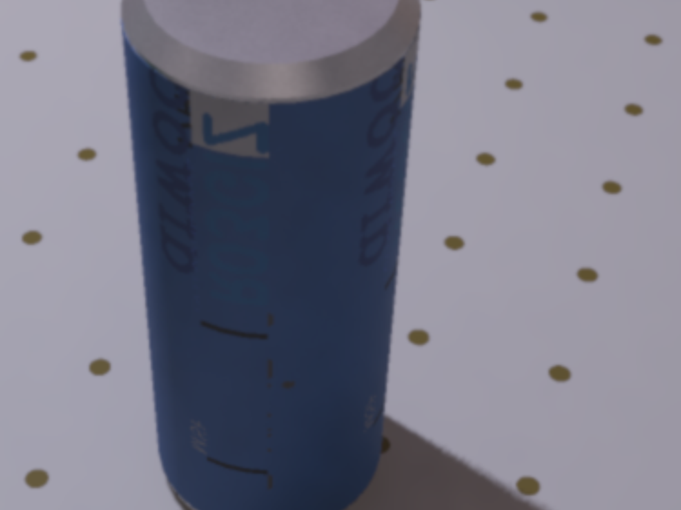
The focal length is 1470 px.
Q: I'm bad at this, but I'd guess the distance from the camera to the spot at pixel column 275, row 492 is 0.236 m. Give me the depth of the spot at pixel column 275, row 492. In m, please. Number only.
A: 0.319
